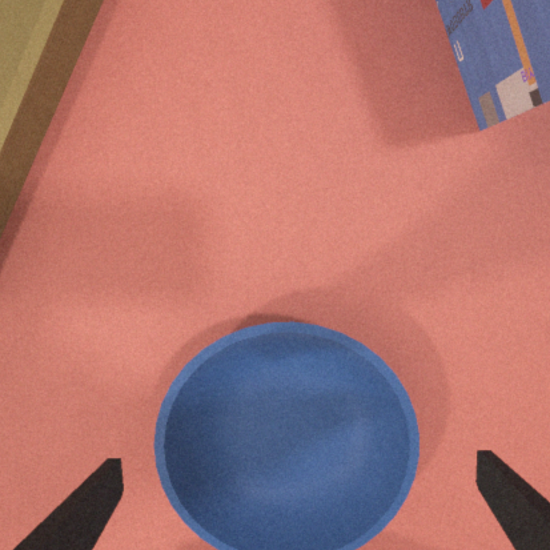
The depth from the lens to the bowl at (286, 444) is 0.147 m.
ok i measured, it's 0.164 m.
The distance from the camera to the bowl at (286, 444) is 0.164 m.
